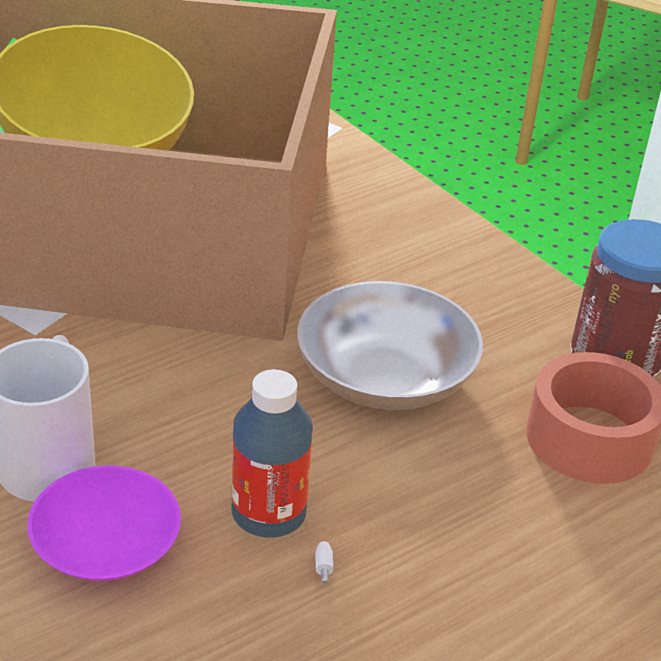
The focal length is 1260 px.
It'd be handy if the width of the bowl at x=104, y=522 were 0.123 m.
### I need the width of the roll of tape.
Just about 0.096 m.

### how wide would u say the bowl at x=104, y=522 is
Maybe 0.106 m.

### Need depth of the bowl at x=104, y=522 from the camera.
About 0.912 m from the camera.

